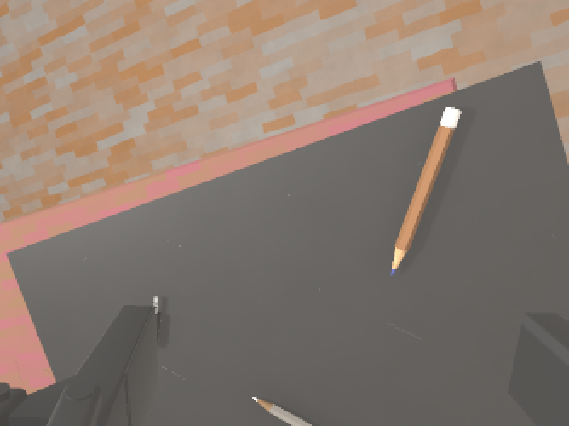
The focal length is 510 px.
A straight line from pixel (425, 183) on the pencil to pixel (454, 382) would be 13.8 cm long.
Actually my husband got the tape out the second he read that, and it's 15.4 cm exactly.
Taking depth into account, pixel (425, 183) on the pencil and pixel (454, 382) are 15.4 cm apart.
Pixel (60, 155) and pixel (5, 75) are 33.9 cm apart.
